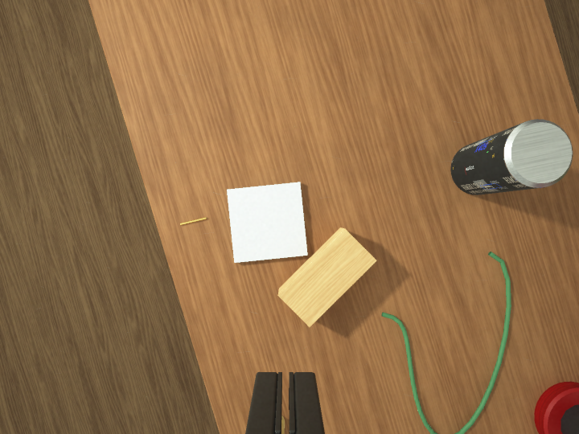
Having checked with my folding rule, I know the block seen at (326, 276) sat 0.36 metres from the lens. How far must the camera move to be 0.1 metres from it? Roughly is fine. It works out to 0.26 metres.
